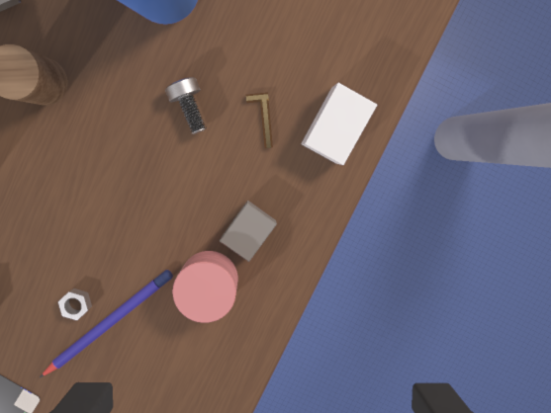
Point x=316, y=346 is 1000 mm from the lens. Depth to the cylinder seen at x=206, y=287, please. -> about 308 mm
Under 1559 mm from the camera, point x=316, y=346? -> yes
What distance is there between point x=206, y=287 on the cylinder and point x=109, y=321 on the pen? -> about 81 mm
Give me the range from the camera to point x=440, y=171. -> about 965 mm
